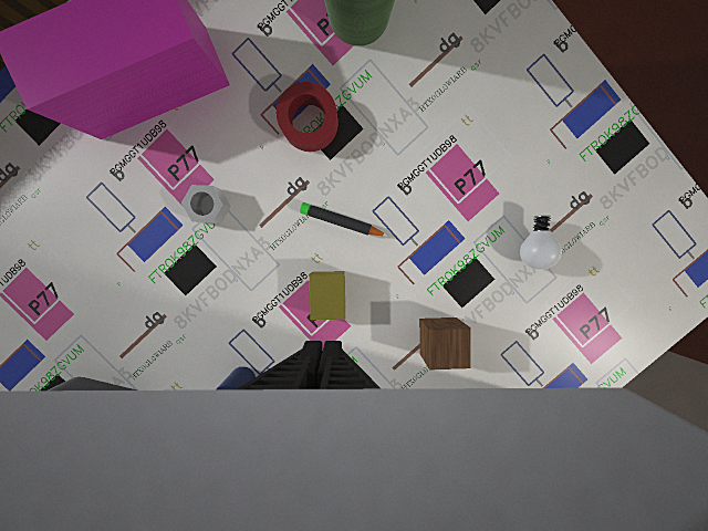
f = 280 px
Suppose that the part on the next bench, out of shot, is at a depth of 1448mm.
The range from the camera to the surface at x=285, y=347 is 280mm.
